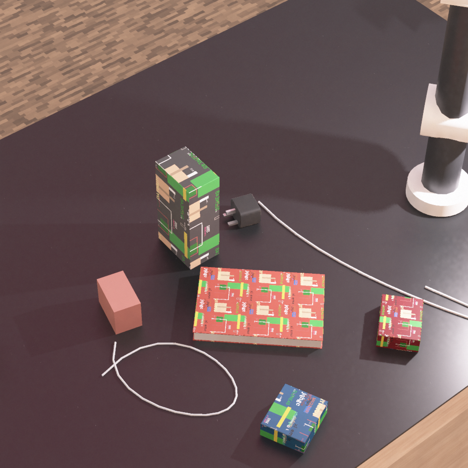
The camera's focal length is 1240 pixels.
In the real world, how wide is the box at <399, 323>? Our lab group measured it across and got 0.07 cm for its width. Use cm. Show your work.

0.07 cm can't be right, so I'll go by the picture.
Distance: about 195.2 cm
Edges: (378, 320), (421, 325)
Span in the image = sqrt((421 - 378)^2 + (325 - 320)^2) = 43 px
Real span = distance * span in the image / focal length = 195.2 * 43 / 1240 = 6.8 cm
